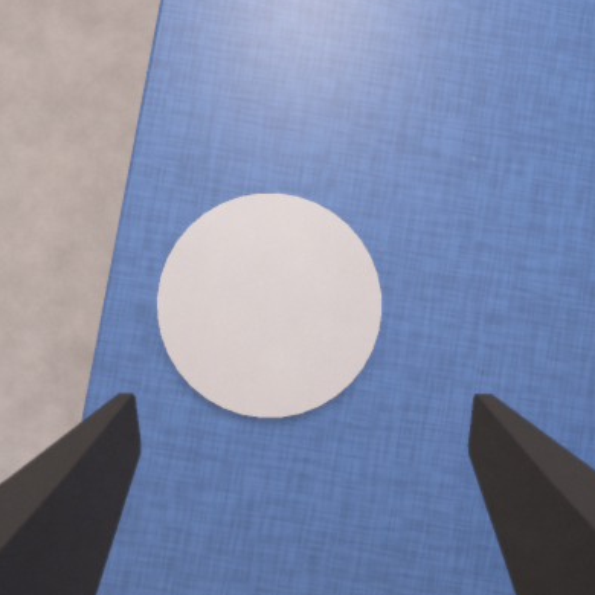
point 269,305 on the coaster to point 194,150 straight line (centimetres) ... 7.7
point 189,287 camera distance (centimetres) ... 24.5
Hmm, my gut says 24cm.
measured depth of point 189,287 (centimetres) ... 24.5
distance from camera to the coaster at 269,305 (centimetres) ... 24.7
